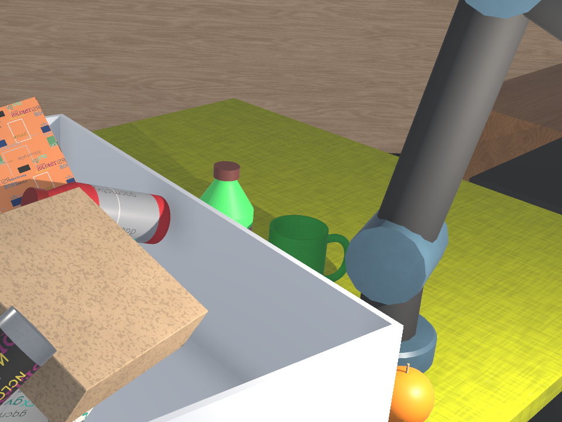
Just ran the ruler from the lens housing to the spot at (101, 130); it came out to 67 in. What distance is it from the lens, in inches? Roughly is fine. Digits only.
67
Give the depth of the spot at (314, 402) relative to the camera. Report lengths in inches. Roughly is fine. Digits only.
29
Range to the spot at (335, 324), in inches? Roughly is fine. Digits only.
33
